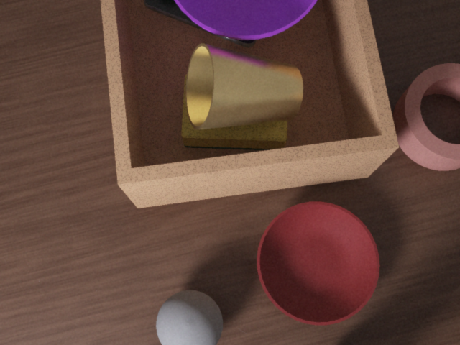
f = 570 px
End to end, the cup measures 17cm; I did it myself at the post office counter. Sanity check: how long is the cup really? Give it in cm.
17
